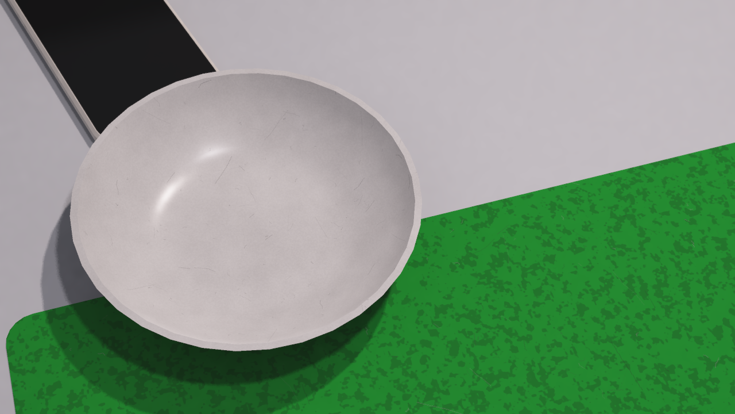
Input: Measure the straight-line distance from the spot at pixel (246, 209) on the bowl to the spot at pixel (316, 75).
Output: Approximately 9.3 centimetres.
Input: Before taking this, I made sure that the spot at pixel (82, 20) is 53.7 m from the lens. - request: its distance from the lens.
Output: About 53.7 centimetres, going by the photo. Is 53.7 m a typo?
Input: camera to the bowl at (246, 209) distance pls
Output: Its depth is about 47.6 centimetres.
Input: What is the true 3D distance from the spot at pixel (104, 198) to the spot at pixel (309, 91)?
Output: Close to 10.6 centimetres.
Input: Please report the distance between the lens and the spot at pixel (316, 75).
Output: I'd estimate 53.3 centimetres.
